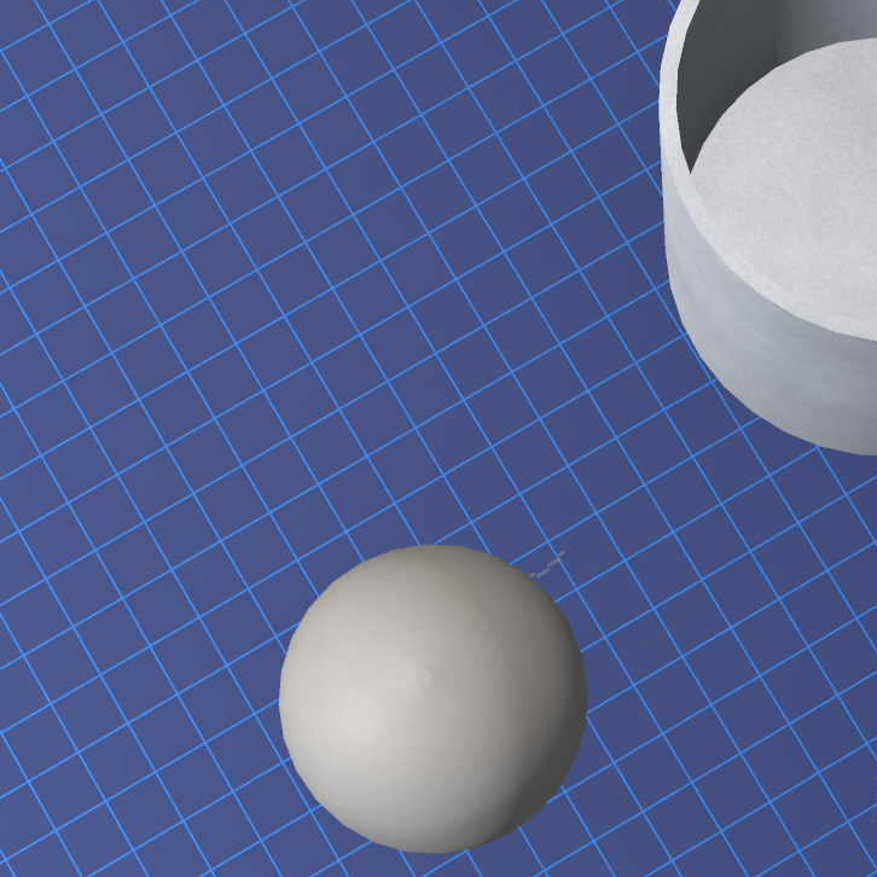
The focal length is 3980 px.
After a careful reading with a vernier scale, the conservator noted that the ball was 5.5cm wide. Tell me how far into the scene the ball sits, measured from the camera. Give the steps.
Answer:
True size = 5.5 cm (from the question)
Endpoints: (281, 724), (584, 673)
Apparent size = sqrt((584 - 281)^2 + (724 - 673)^2) = 307 px
Distance = focal length * true size / apparent size = 3980 * 5.5 / 307 = 71.3 cm
